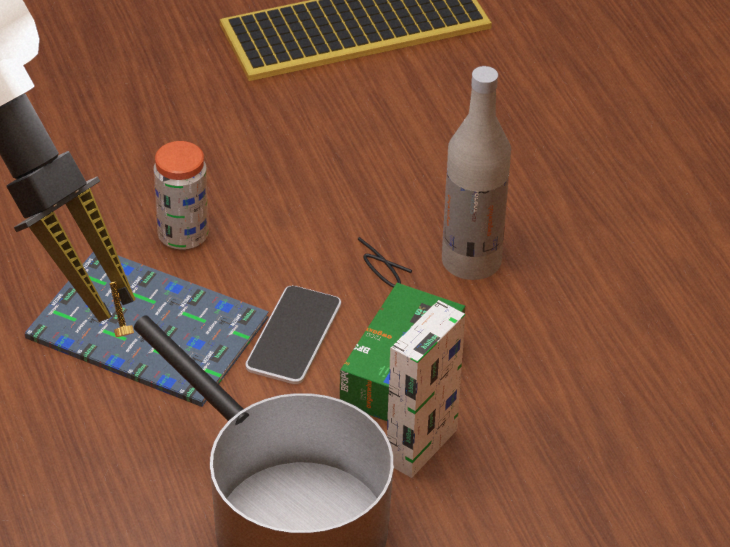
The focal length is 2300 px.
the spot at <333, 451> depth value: 8.6 ft.
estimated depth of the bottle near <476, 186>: 9.1 ft.
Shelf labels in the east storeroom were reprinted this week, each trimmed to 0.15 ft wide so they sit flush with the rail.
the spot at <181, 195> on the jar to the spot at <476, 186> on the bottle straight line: 1.2 ft.
